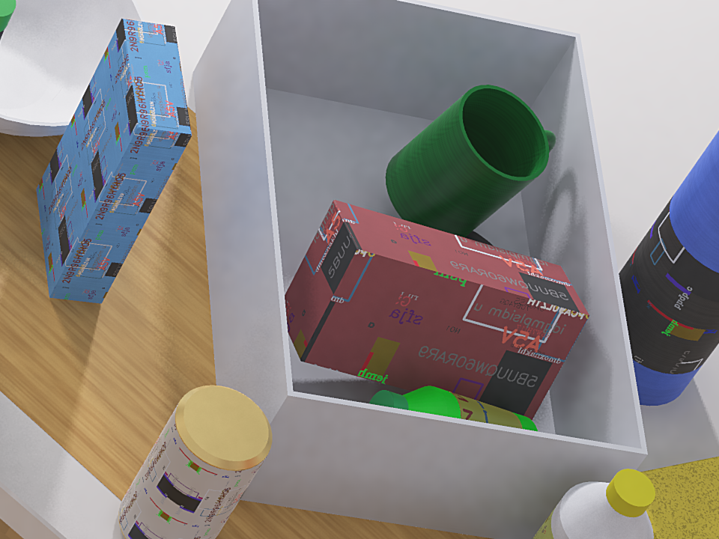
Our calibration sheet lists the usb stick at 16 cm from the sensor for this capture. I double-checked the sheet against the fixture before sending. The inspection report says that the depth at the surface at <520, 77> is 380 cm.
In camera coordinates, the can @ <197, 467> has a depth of 326 cm.
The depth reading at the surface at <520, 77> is 380 cm.
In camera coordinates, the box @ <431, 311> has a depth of 349 cm.
